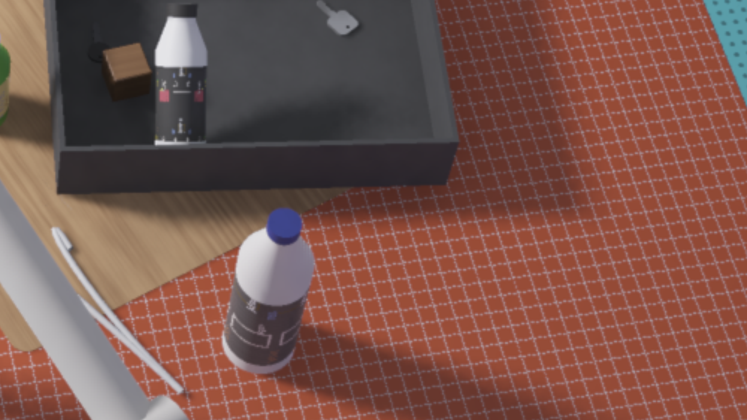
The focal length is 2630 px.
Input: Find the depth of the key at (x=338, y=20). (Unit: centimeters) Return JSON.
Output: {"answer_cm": 266}
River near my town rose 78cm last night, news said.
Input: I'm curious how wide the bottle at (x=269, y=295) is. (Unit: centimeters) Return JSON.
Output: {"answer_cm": 6}
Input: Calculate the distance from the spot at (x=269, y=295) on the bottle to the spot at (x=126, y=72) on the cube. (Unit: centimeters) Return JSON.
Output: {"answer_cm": 34}
